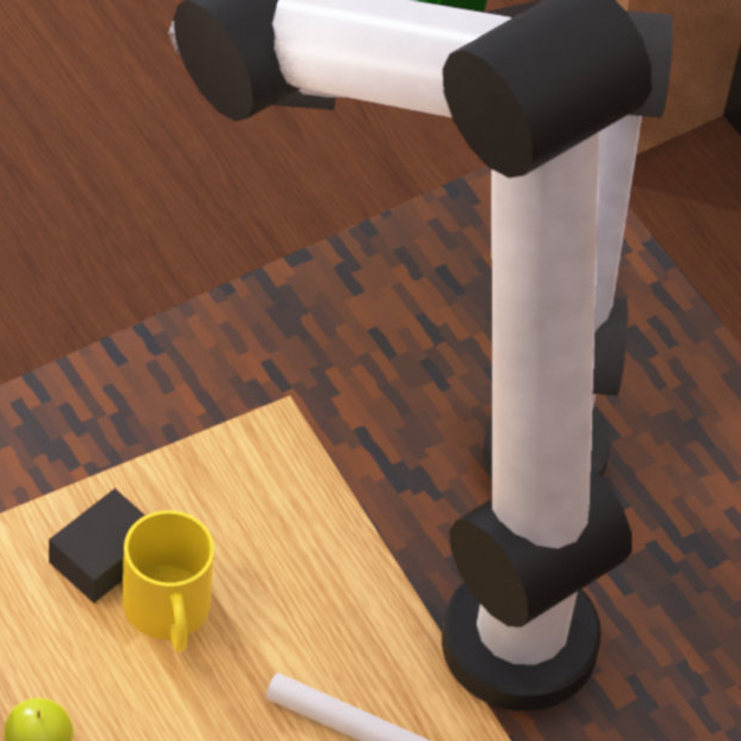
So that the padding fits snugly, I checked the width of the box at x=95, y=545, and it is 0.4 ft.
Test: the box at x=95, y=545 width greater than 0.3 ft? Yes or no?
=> Yes.
